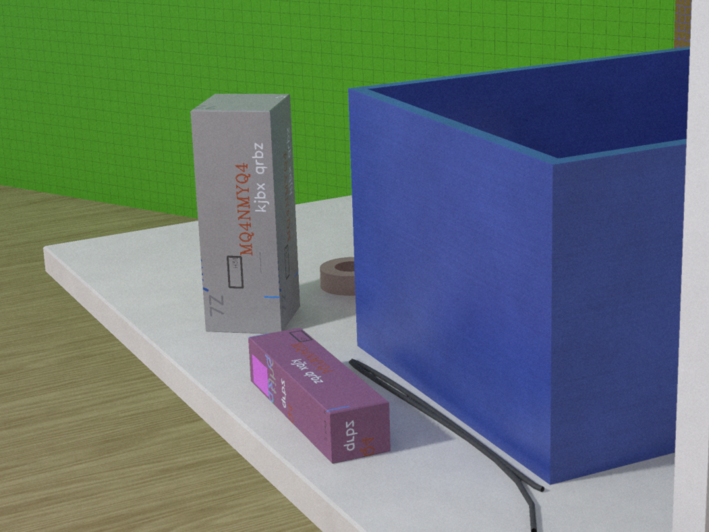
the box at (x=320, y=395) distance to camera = 103.6cm
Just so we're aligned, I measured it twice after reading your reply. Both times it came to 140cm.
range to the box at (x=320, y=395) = 140cm
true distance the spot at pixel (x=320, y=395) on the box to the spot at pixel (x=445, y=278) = 17.1cm
